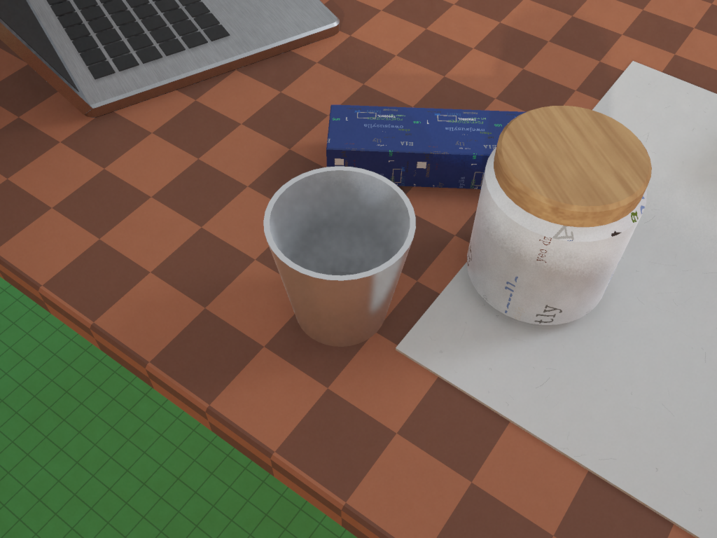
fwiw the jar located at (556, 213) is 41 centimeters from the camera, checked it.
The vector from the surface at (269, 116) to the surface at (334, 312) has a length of 26 centimeters.
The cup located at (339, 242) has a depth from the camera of 50 centimeters.
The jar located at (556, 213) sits 41 centimeters from the camera.
